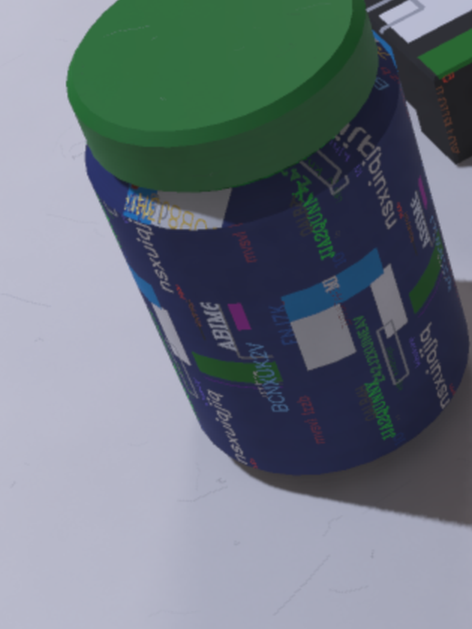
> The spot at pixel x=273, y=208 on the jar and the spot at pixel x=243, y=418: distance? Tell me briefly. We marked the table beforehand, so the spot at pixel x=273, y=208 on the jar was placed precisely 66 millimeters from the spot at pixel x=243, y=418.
The stated value is 66 millimeters.
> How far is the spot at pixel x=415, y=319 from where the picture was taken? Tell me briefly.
That's 373 millimeters.
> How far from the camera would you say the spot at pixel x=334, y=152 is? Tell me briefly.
It's 337 millimeters away.
